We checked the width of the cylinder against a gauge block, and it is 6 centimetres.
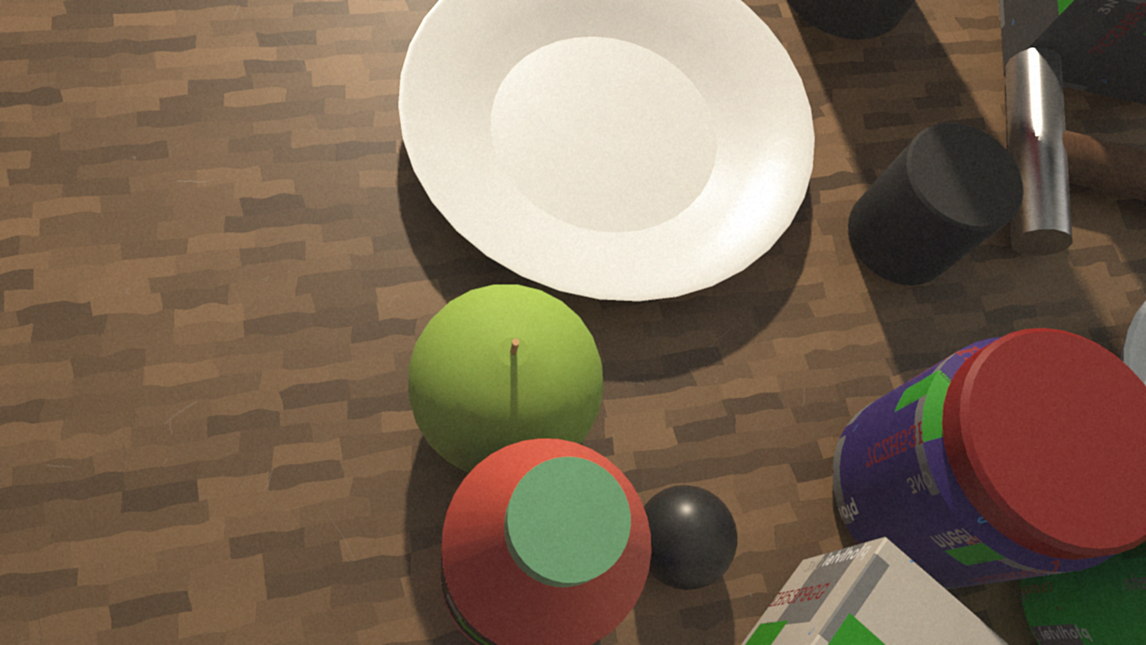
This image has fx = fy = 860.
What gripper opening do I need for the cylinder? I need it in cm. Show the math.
Physical size = 6.0 cm (from the question)
Answer: 6.0 cm
